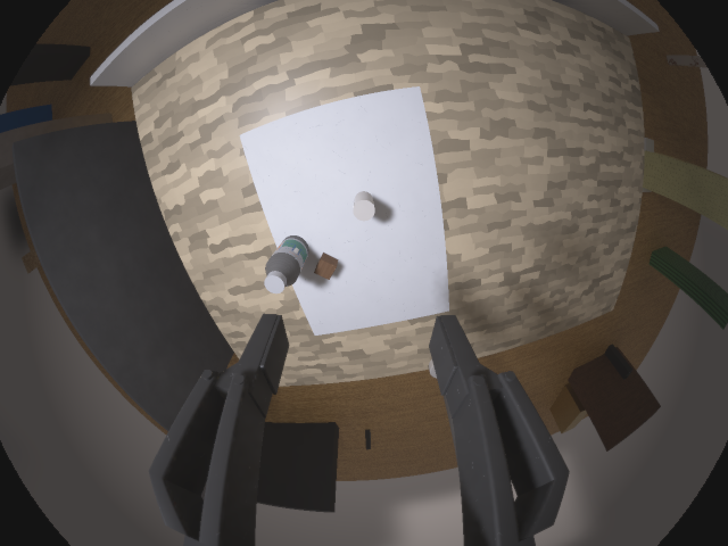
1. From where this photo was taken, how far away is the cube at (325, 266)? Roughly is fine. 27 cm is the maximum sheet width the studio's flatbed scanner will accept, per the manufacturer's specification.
Looks like 42 cm.
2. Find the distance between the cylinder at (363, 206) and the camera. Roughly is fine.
The camera is 34 cm from the cylinder at (363, 206).
